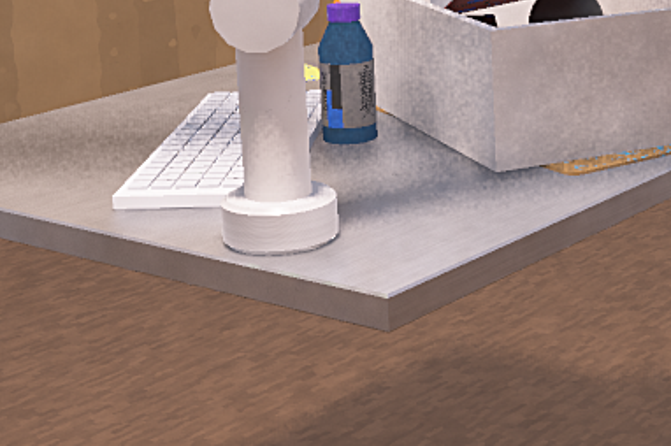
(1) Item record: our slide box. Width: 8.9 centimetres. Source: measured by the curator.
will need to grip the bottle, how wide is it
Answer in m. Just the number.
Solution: 0.05
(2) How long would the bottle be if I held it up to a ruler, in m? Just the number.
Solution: 0.13
